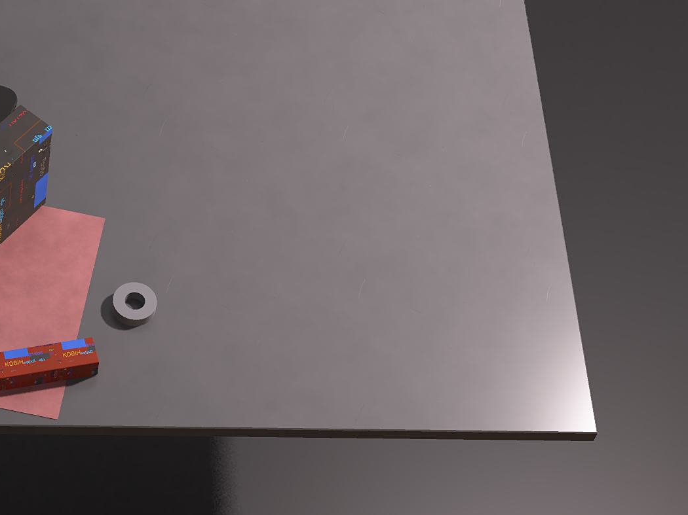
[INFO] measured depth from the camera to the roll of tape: 11ft
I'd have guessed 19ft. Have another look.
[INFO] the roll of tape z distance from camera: 11ft
